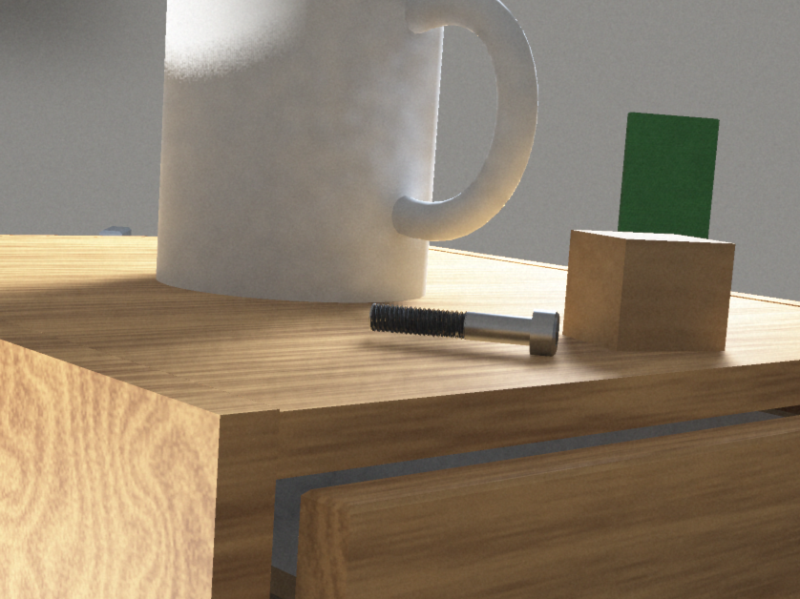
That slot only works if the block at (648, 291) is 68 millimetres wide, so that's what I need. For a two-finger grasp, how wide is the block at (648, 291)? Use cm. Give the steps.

Distance from the camera ~ 28.4 cm
Edge pixels: (643, 350), (653, 234)
Size in the image = sqrt((653 - 643)**2 + (350 - 234)**2) = 116 px
Focal length ~ 1330 px
Real size = distance from the camera * size in the image / focal length = 28.4 * 116 / 1330 = 2.5 cm
